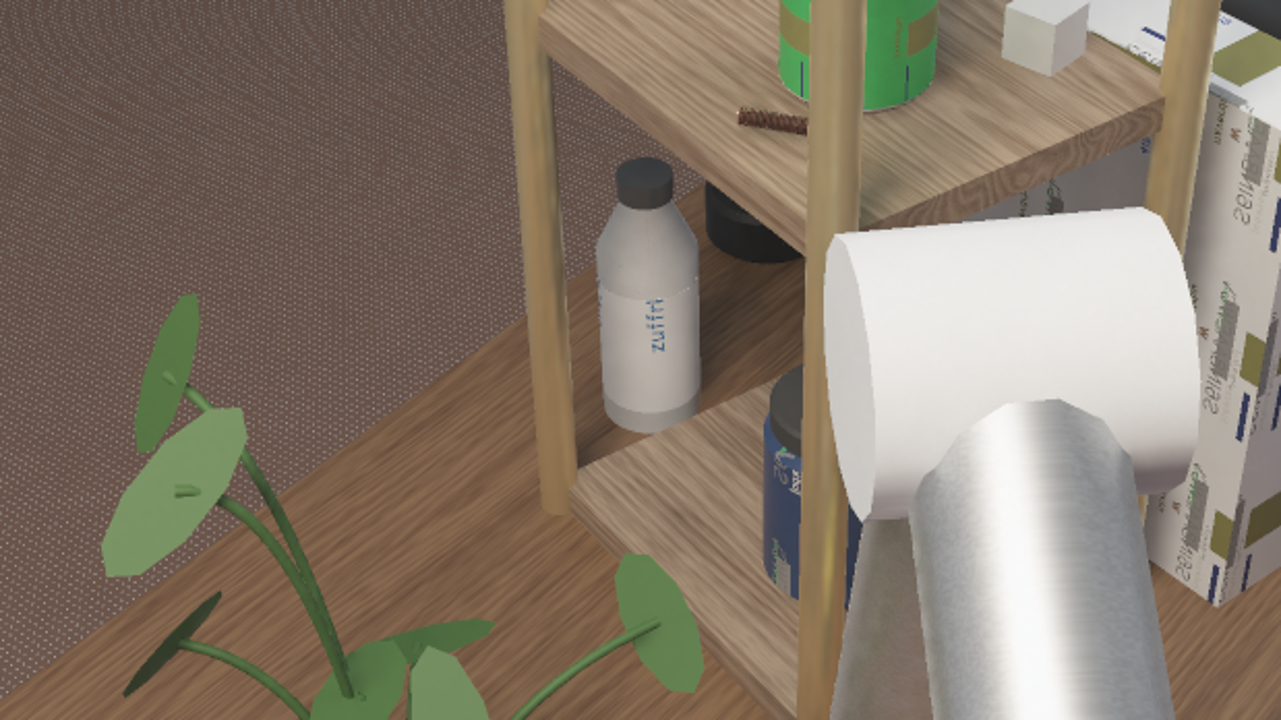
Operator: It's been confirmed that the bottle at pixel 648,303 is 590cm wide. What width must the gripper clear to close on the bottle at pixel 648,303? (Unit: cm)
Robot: About 5.3cm, going by the photo. Is 590cm a typo?
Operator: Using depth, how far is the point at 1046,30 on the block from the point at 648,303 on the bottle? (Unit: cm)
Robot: 31.6cm
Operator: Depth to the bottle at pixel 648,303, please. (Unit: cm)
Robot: 121.2cm
